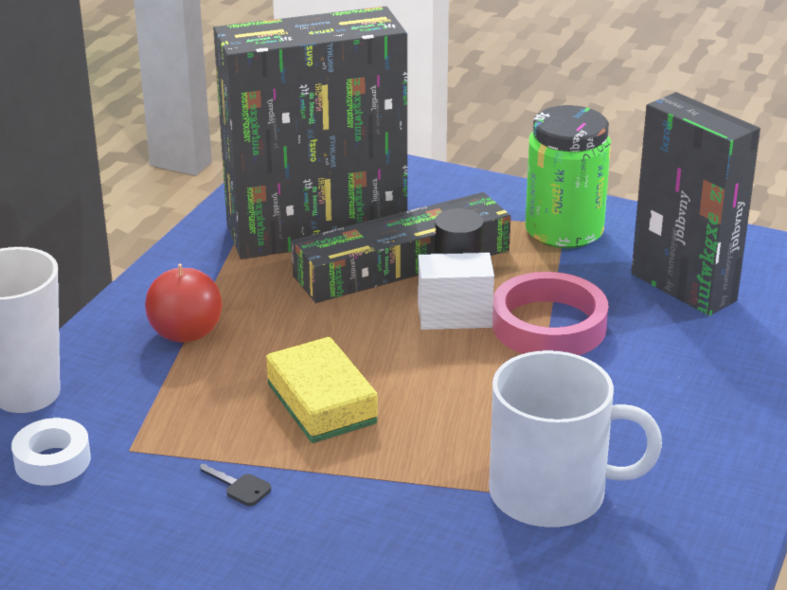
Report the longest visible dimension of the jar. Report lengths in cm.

13

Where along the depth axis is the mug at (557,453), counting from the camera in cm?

106

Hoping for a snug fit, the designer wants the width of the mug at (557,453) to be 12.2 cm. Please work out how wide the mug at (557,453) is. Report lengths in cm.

11.9

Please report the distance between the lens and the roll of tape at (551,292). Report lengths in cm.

133.8

